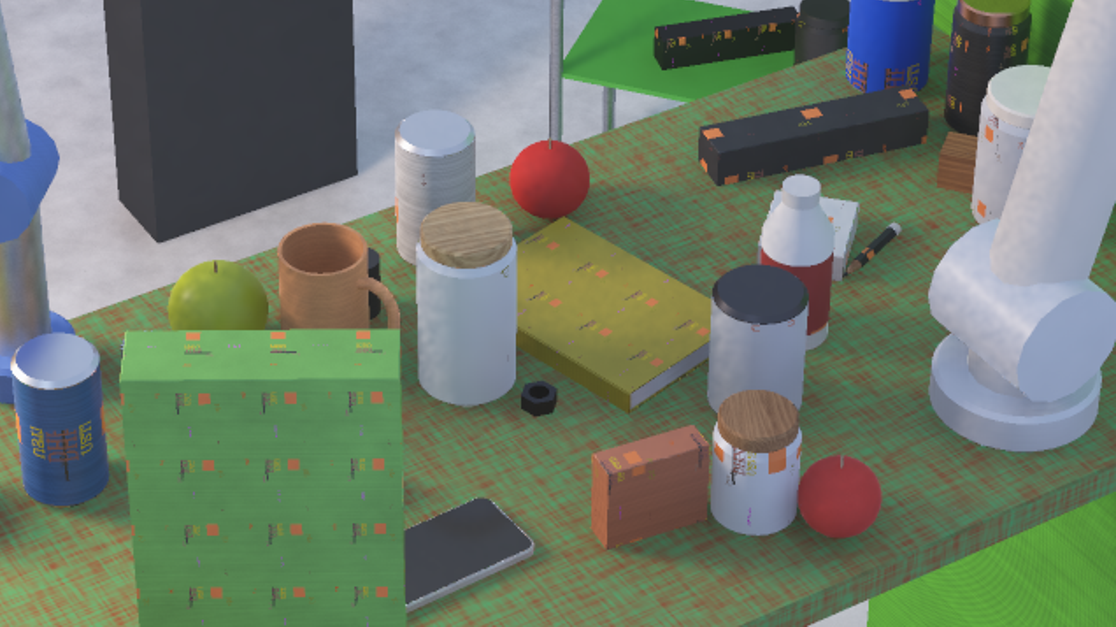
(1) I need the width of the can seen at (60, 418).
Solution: I'd estimate 0.06 meters.
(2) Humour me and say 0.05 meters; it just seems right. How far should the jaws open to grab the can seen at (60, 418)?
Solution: 0.06 meters or so.
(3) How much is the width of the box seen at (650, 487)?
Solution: 0.09 meters, roughly.
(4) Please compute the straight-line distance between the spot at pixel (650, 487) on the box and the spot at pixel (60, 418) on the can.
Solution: Around 0.44 meters.
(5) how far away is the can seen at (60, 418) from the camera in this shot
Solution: I'd say 2.43 meters.
